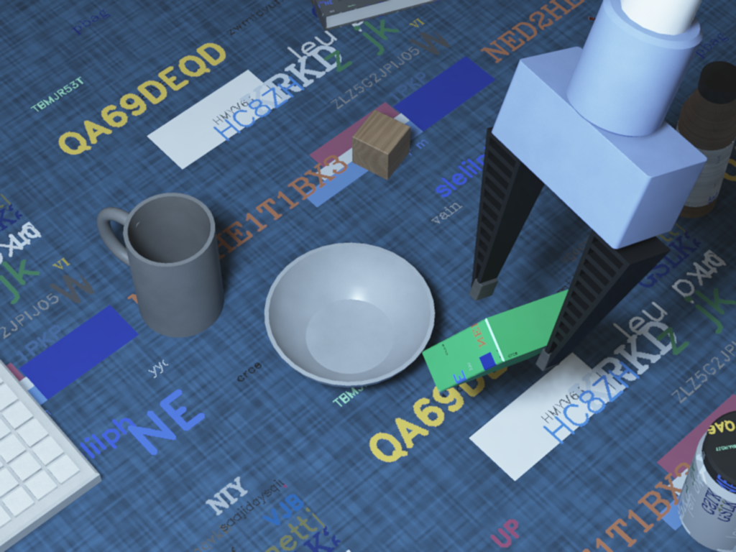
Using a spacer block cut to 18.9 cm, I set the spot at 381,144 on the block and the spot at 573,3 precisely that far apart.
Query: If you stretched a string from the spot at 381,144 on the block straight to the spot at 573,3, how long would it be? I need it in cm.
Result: 18.9 cm.
